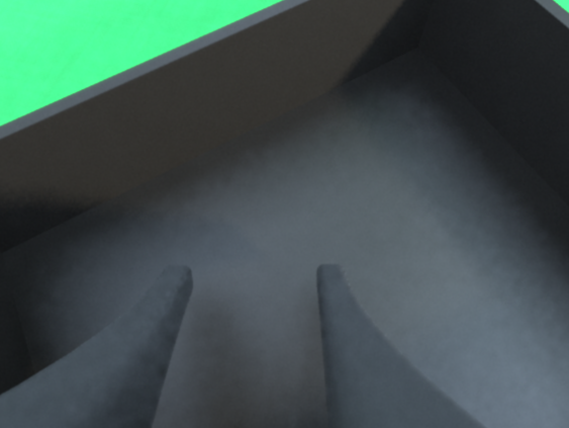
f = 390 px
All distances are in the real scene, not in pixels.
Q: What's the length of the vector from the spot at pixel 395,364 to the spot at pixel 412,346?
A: ~5.3 cm
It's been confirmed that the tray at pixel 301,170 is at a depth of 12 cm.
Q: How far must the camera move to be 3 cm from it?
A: It works out to 9 cm.
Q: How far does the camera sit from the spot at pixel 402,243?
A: Depth: 10.9 cm.
